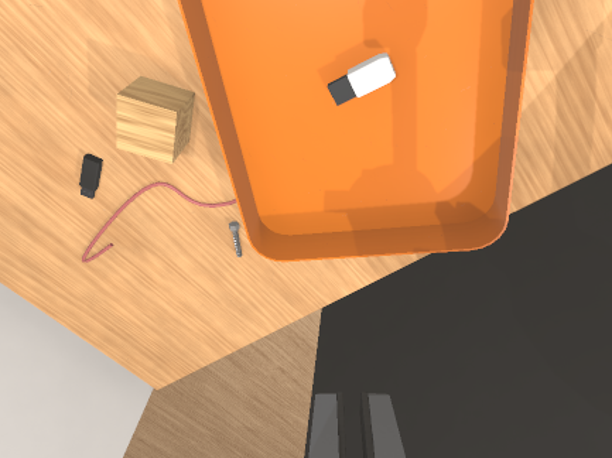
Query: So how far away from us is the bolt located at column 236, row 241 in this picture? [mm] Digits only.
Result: 466
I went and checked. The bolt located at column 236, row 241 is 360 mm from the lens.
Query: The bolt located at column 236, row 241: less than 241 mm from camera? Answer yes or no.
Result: No.
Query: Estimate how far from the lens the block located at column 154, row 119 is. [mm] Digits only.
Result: 277
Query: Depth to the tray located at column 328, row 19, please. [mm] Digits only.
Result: 266
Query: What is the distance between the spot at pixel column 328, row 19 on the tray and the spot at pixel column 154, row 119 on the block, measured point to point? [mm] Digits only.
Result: 117
